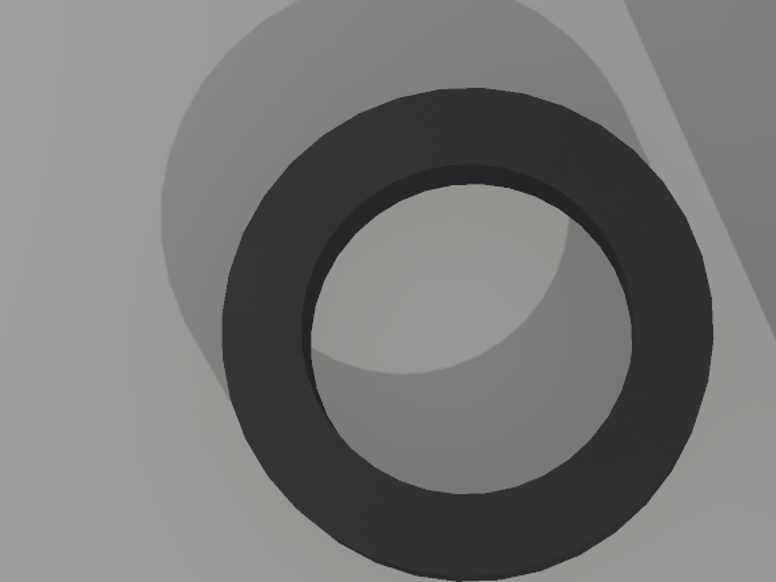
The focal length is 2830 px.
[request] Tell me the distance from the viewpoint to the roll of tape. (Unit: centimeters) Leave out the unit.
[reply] 65.3
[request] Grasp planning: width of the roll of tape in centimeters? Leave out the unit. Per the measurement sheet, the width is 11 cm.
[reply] 11
